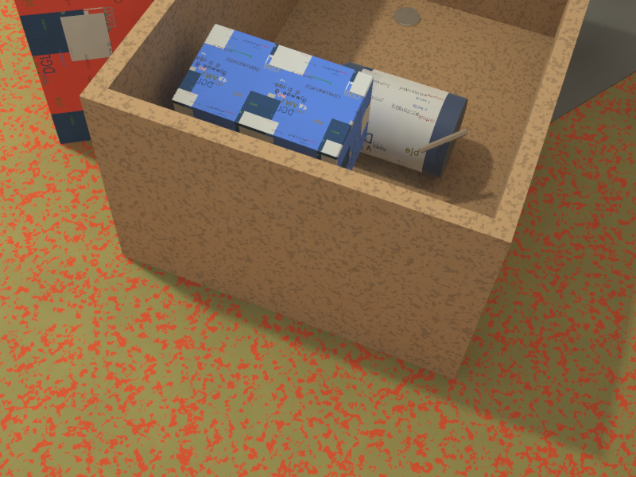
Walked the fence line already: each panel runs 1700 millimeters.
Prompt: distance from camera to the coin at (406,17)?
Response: Relative to the camera, the coin at (406,17) sits at a depth of 784 millimeters.

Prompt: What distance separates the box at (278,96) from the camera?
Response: Relative to the camera, the box at (278,96) sits at a depth of 542 millimeters.

